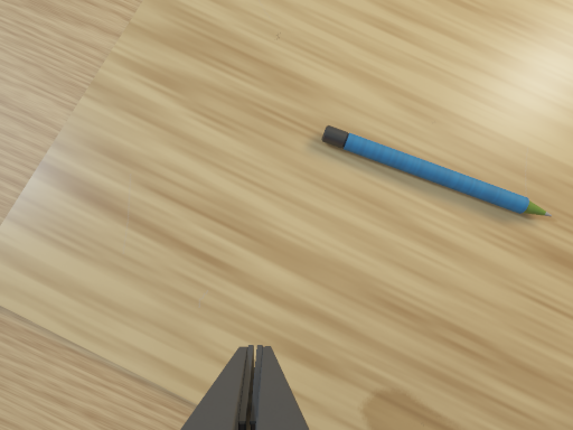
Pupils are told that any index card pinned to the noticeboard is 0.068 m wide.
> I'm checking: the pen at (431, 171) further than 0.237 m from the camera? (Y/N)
N
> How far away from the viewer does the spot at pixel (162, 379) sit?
~0.181 m
